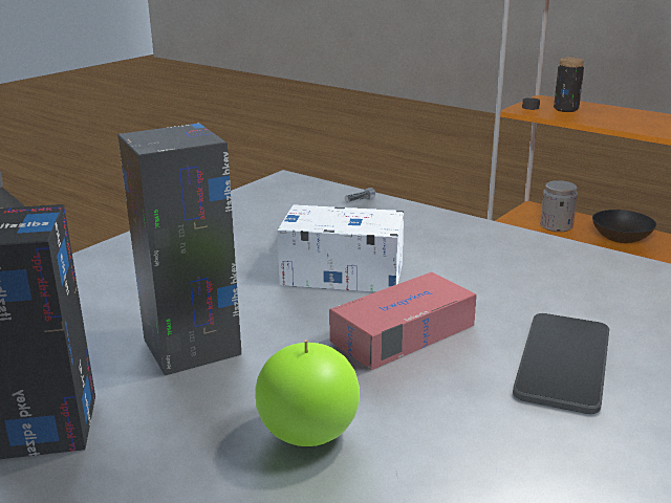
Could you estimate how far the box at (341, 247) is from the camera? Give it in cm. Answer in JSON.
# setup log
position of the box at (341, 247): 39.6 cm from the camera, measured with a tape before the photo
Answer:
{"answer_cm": 39.6}
